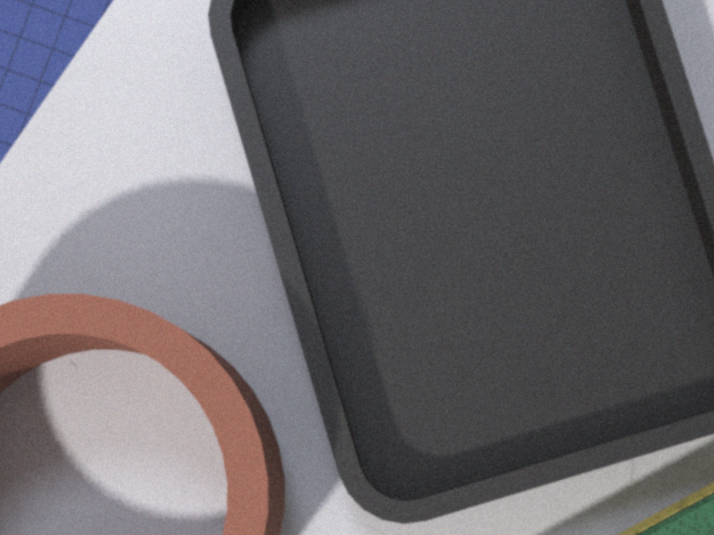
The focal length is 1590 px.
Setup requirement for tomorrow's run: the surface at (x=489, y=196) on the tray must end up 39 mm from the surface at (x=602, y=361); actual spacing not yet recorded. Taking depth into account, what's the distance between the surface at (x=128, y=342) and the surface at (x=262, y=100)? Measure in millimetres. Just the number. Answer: 86
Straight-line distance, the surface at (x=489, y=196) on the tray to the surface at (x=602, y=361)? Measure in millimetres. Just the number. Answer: 53
